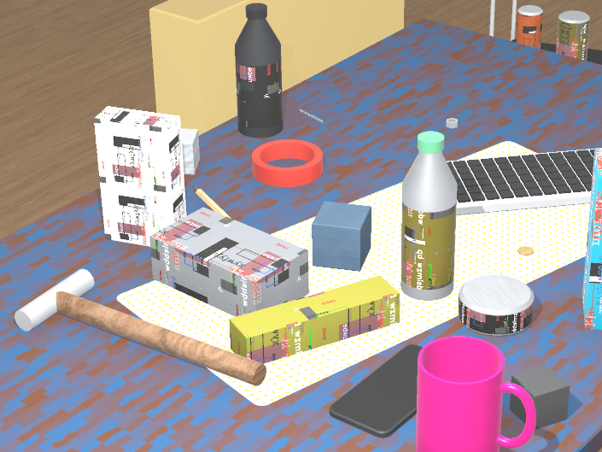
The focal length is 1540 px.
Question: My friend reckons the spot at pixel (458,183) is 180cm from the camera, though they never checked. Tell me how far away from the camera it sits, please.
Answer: About 203cm.

